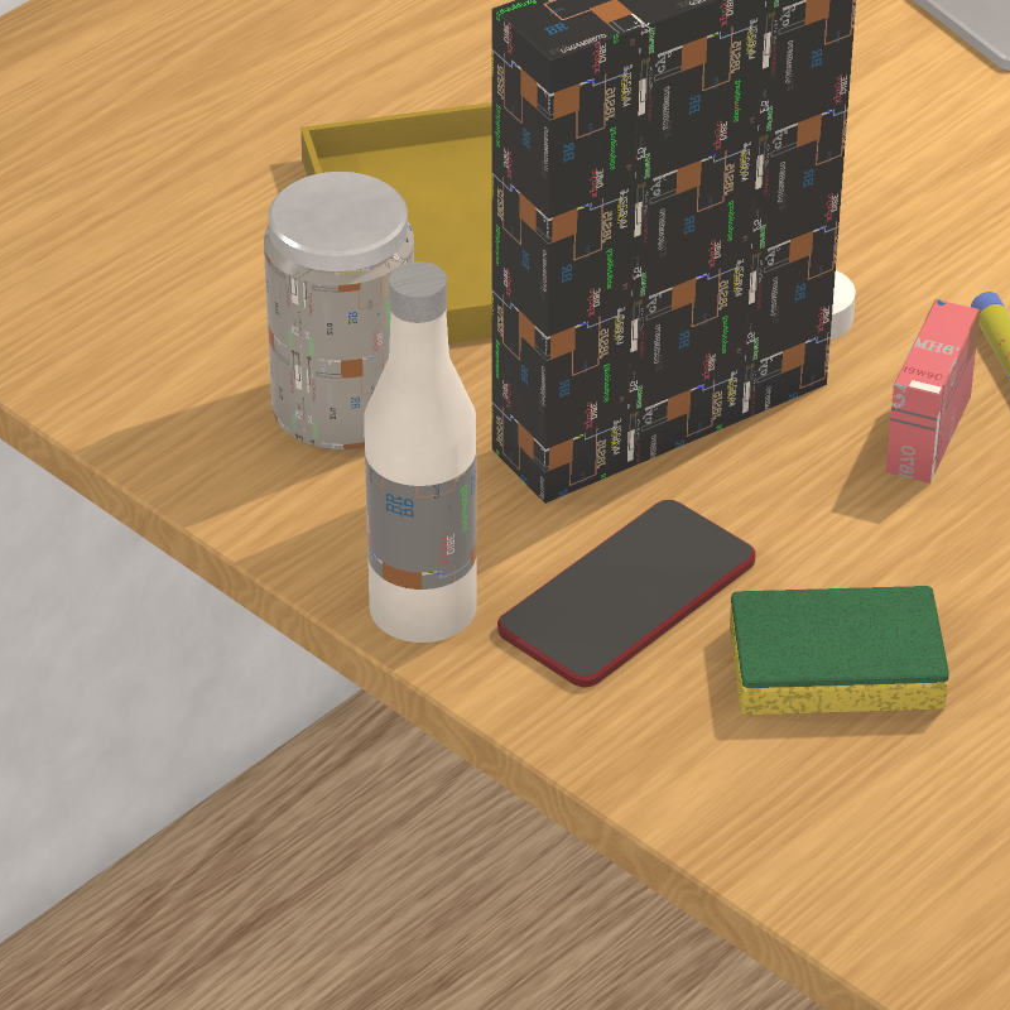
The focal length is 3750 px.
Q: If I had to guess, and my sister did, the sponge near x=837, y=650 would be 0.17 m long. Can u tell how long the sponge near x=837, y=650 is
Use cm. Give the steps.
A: Distance ≈ 203.1 cm
Endpoints: (734, 653), (944, 646)
Apparent size = √((944 − 734)² + (653 − 646)²) = 210 px
Physical size = distance × apparent size / focal length = 203.1 × 210 / 3750 = 11.4 cm
